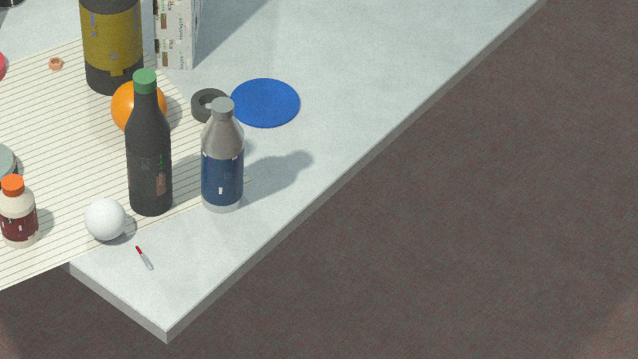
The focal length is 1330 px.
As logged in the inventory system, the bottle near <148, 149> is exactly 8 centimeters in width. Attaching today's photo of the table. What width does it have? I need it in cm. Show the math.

Physical span ≈ 8.0 cm, as given
There's nothing to calculate: the width is 8.0 cm.
